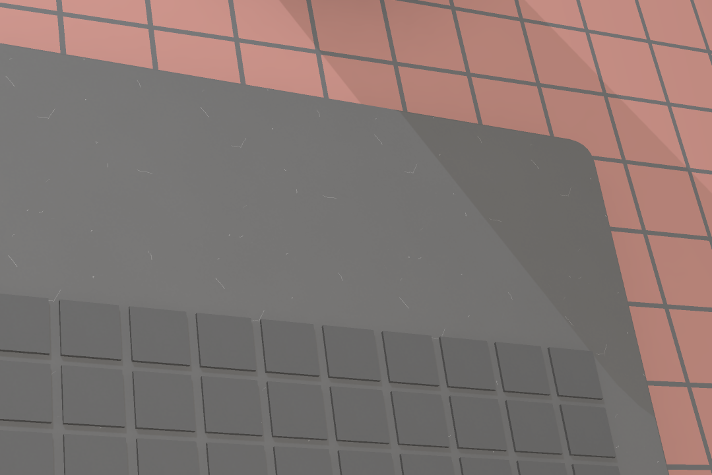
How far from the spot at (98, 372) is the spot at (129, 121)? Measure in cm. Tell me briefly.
8.2 cm
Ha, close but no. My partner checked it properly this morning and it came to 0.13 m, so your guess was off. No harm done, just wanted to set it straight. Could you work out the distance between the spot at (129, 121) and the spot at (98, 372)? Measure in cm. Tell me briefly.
From what you told me, 13 cm.
